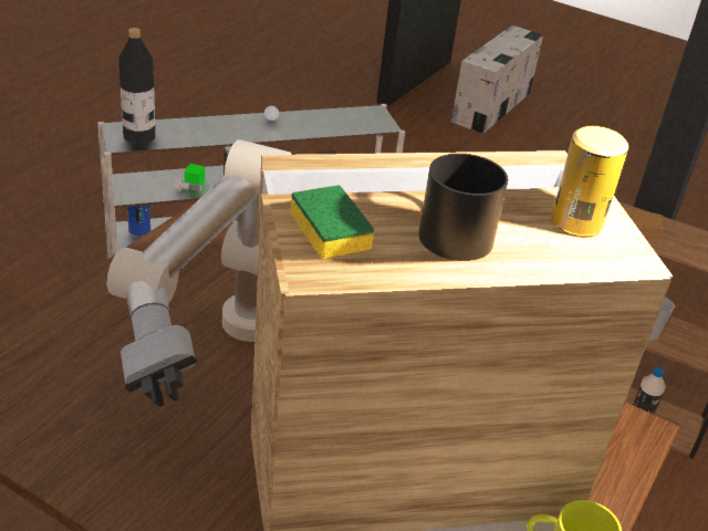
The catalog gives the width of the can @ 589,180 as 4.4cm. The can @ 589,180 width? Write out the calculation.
True span ≈ 4.4 cm (your figure)
Answer: 4.4 cm
